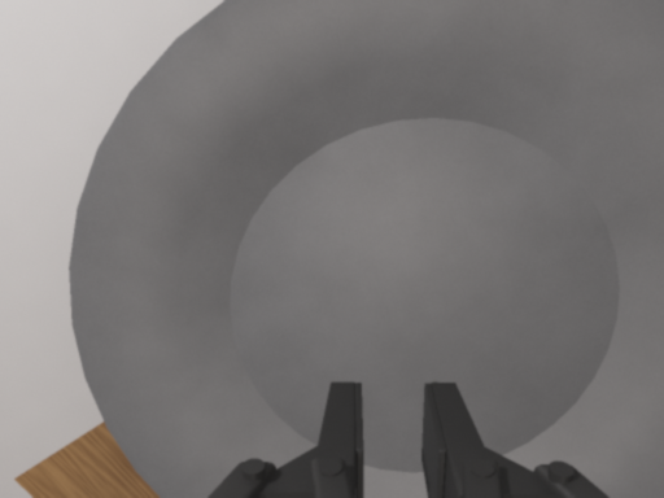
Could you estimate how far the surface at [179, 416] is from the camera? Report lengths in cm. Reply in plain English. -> The depth of the surface at [179, 416] is 23 cm.
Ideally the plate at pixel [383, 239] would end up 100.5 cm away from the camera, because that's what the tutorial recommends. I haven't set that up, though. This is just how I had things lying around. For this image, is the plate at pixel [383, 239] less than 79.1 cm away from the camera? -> yep
